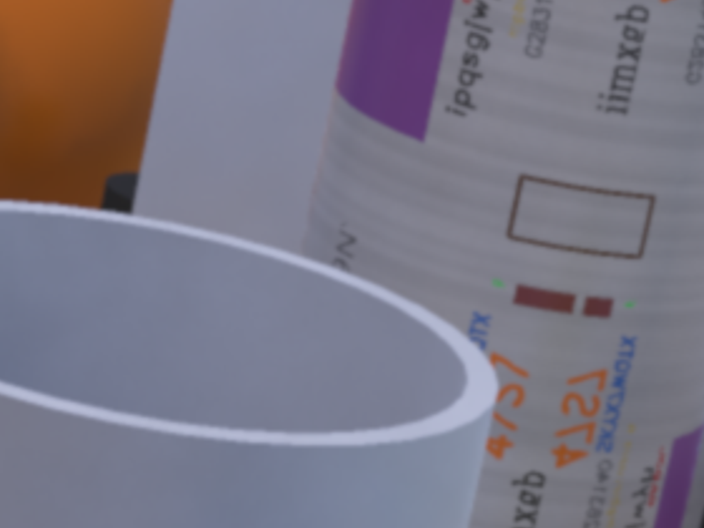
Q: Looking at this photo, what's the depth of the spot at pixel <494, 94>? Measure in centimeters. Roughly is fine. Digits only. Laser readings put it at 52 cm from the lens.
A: 52
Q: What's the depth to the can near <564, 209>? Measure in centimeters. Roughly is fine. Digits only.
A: 52
